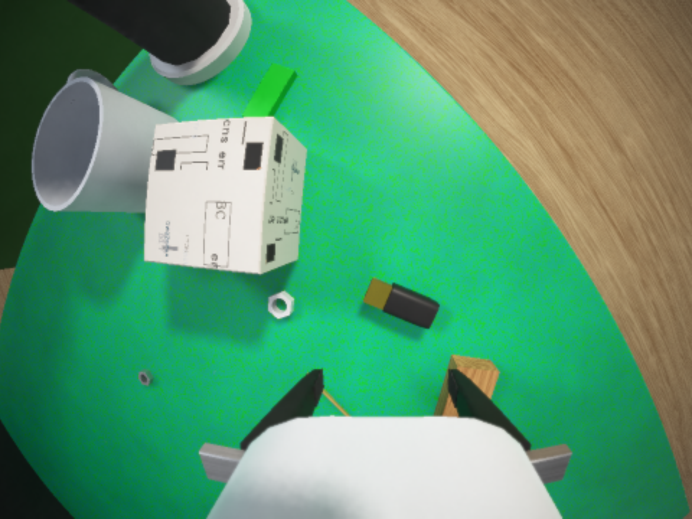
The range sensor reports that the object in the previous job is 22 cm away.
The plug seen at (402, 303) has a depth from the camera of 20 cm.
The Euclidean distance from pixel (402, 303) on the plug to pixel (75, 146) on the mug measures 27 cm.
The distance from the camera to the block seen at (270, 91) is 21 cm.
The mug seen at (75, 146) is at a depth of 18 cm.
